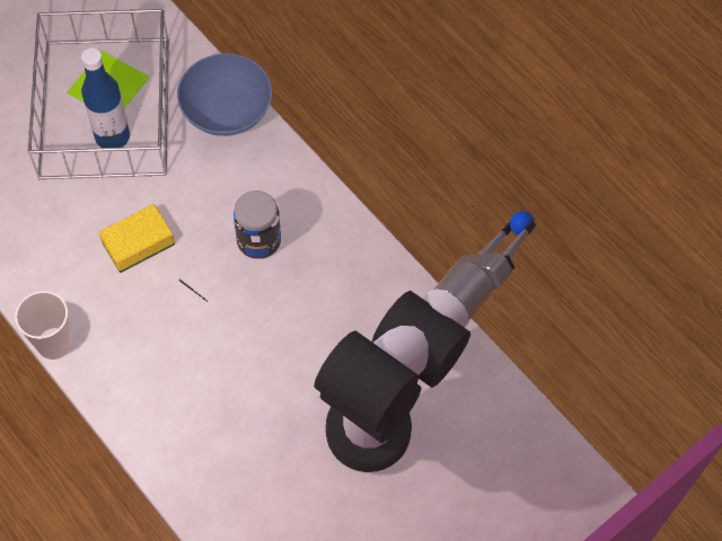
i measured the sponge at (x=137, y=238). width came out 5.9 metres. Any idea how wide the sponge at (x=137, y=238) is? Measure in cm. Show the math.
5.9 metres can't be right, so I'll go by the picture.
Distance from the camera ≈ 224.2 cm
Opposite edges: (109, 252), (166, 223)
Apparent span = √((166 − 109)² + (252 − 223)²) = 64 px
Focal length ≈ 1400 px
Real span = distance from the camera × apparent span / focal length = 224.2 × 64 / 1400 = 10.2 cm
